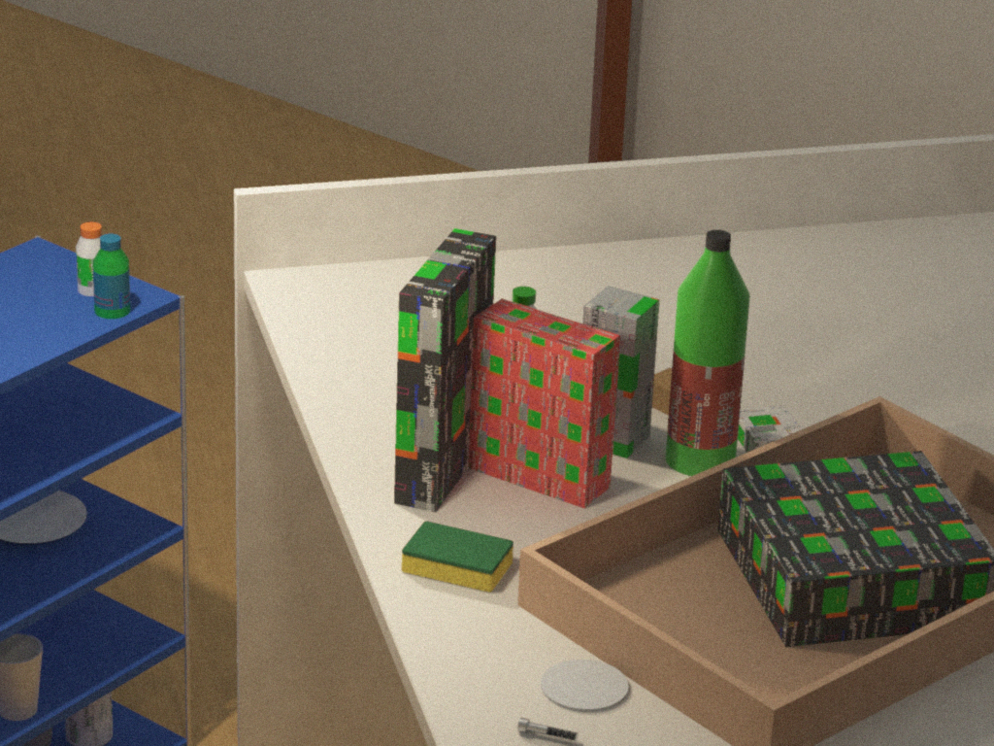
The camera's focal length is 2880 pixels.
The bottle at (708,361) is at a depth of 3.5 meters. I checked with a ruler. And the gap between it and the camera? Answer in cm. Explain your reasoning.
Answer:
Distance from the camera = 350.0 cm (from the question)
There's nothing to calculate: the depth is 350.0 cm.
